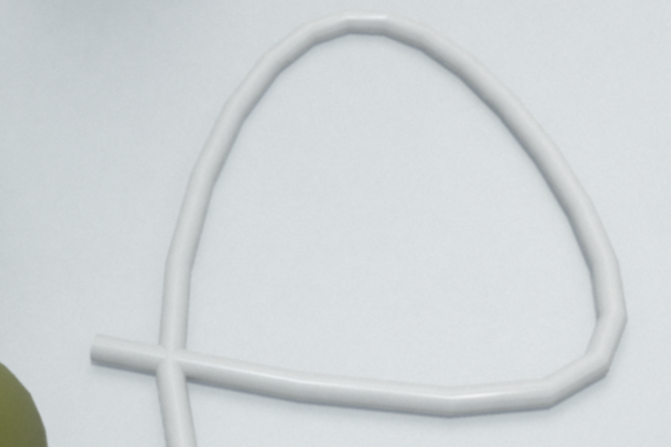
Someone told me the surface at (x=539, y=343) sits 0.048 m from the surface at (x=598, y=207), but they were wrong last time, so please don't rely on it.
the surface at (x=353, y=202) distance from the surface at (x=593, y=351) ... 0.06 m
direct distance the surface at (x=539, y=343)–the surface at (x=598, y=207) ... 0.036 m
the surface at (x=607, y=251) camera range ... 0.261 m
